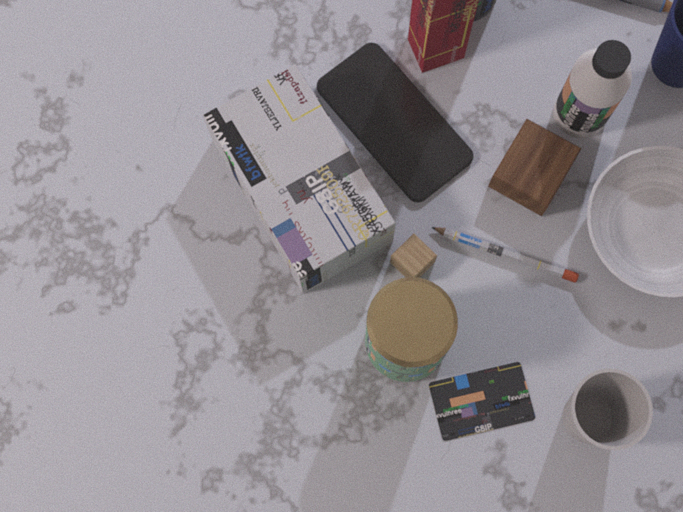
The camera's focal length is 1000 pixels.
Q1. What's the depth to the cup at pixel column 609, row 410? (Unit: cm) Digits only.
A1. 89

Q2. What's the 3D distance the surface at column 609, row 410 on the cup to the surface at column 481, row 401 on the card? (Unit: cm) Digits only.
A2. 11.3

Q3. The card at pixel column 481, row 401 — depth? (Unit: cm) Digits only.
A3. 89.6

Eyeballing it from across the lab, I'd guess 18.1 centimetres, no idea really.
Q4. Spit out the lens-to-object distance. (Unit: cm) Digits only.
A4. 89.6

